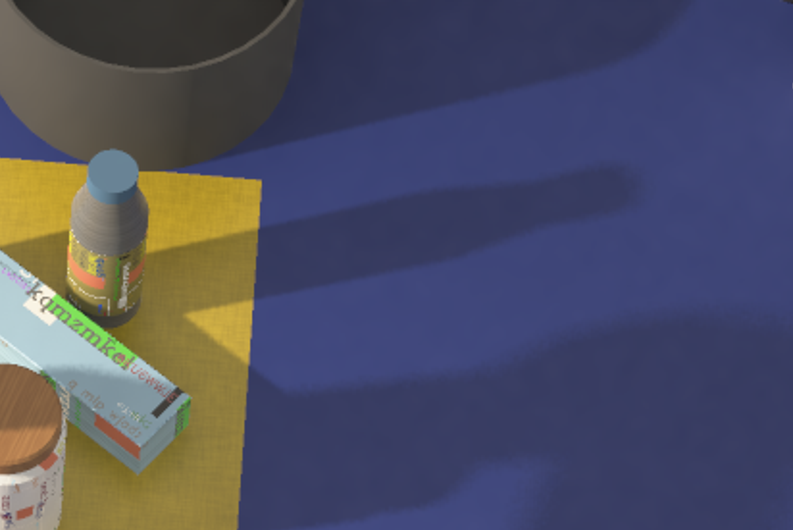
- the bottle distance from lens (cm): 339
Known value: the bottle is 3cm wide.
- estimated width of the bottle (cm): 3
